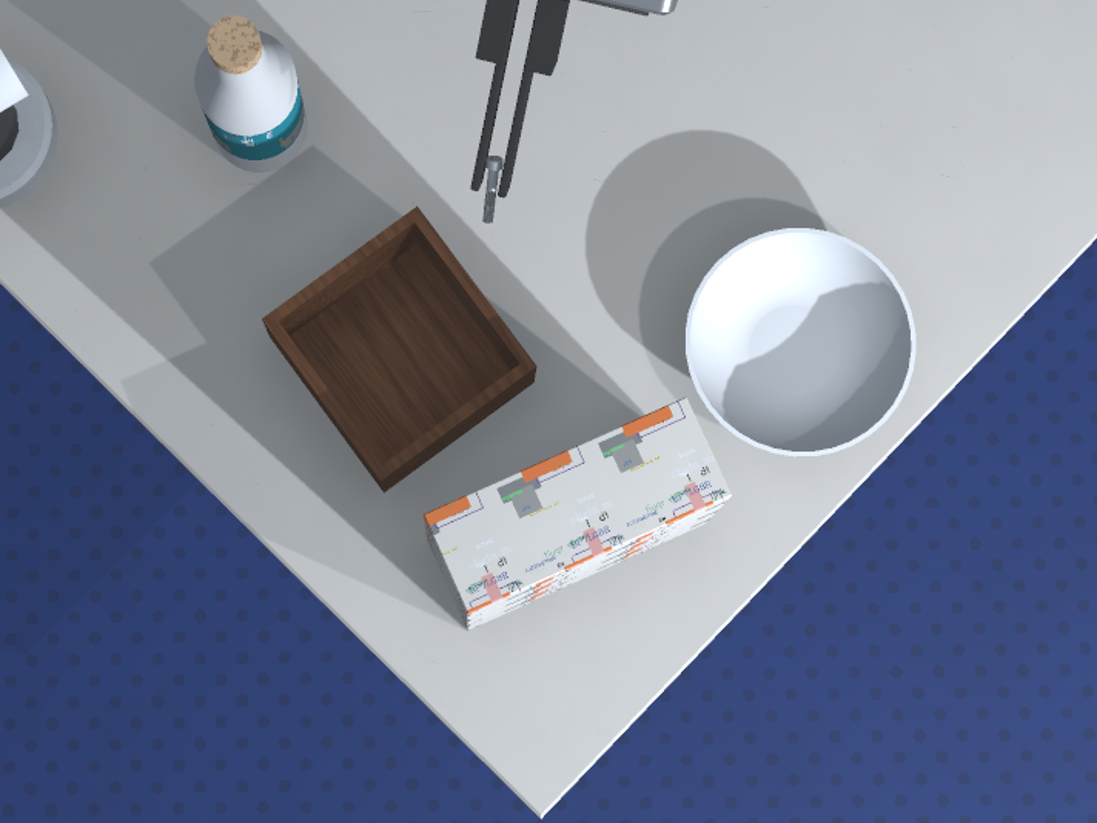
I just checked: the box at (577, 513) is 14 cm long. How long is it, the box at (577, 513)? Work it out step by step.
Physical size = 14.0 cm (from the question)
No estimate is needed, so the answer is 14.0 cm.
